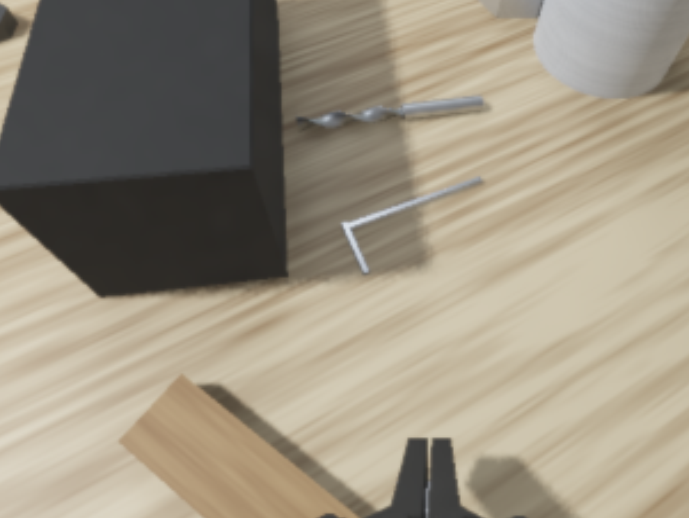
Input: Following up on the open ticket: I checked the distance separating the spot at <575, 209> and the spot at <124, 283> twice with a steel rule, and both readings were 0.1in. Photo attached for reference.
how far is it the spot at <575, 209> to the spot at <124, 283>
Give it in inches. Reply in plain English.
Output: I think there's been a mix-up: it looks like 7.1in, not 0.1in.
